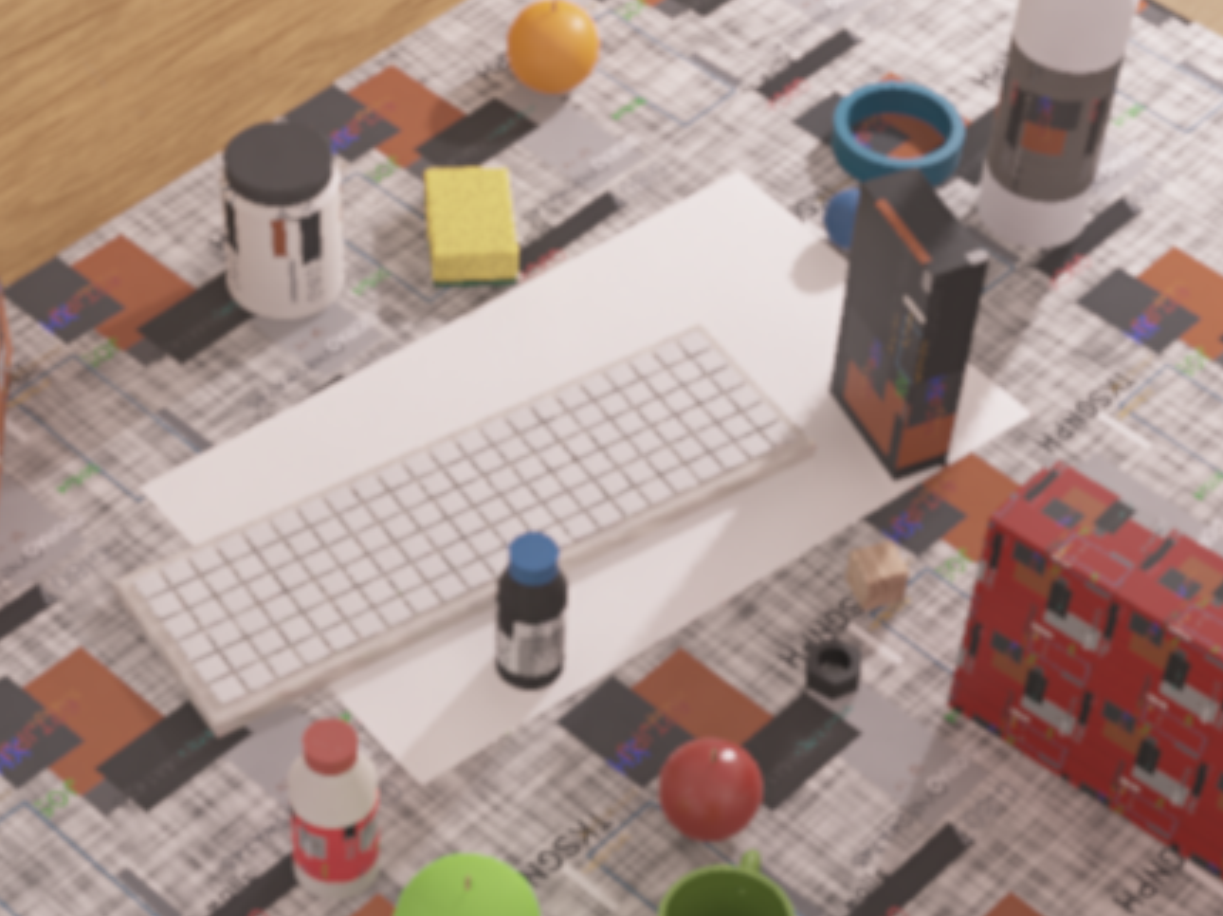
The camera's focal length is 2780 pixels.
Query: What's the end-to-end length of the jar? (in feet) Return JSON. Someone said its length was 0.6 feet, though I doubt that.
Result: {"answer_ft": 0.4}
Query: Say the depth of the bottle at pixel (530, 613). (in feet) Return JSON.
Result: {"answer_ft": 5.3}
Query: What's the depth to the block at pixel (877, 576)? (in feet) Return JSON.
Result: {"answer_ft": 5.6}
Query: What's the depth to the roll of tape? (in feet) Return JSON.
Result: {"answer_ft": 6.5}
